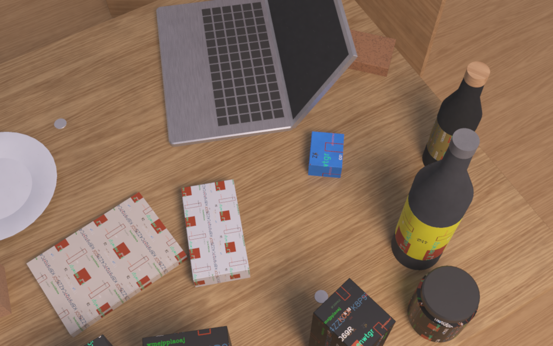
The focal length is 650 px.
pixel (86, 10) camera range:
212.9 centimetres
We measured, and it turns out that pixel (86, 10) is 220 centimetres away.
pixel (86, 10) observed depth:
220 centimetres
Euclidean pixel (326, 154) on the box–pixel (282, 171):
8 centimetres
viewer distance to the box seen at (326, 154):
105.2 centimetres
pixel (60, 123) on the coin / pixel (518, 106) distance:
142.6 centimetres
